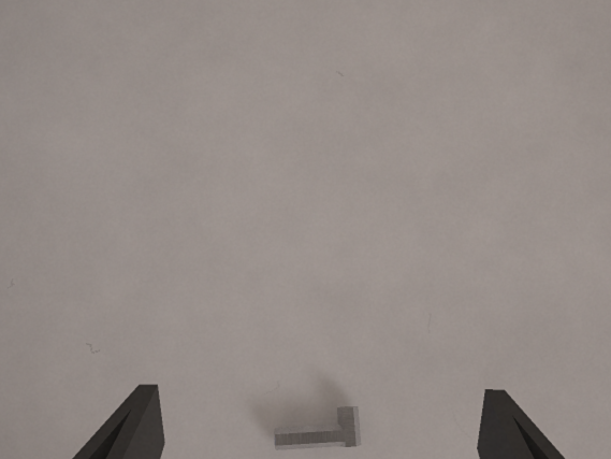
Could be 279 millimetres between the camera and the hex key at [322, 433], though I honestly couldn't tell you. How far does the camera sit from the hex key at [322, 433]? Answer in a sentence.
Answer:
The camera is separated from the hex key at [322, 433] by 250 millimetres.
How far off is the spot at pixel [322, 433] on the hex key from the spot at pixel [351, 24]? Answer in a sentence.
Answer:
The direct distance between the spot at pixel [322, 433] on the hex key and the spot at pixel [351, 24] works out to 198 millimetres.
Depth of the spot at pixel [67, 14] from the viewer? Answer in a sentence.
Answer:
The z-distance from the camera to the spot at pixel [67, 14] is 308 millimetres.
